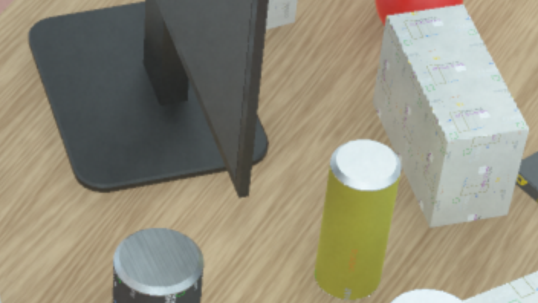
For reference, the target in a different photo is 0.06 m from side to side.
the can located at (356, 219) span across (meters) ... 0.05
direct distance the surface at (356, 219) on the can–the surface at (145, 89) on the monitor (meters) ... 0.29
